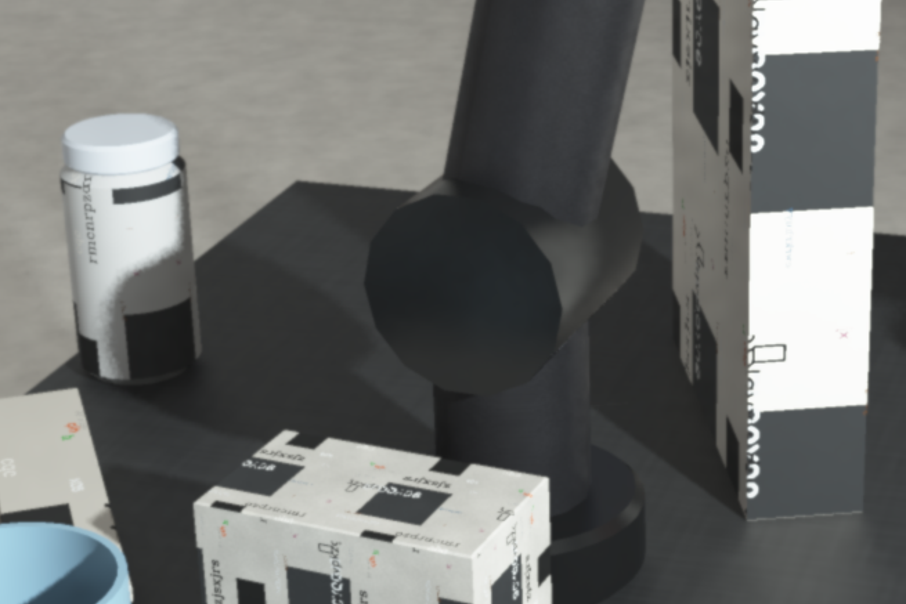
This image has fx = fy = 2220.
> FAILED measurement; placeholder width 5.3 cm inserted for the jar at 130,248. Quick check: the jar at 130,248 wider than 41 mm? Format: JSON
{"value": true}
